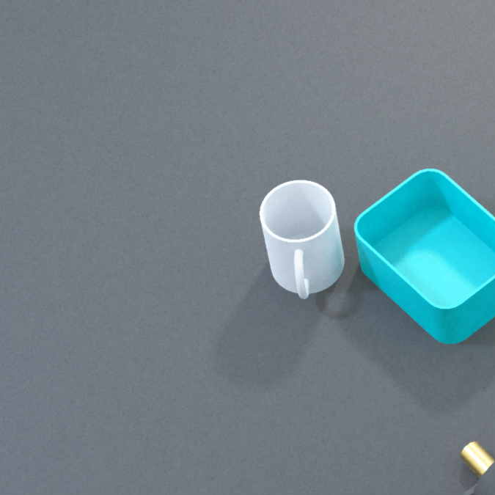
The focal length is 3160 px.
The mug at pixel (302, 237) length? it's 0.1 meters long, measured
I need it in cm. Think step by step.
Actual size: about 10.0 cm (your figure)
So the length is 10.0 cm.
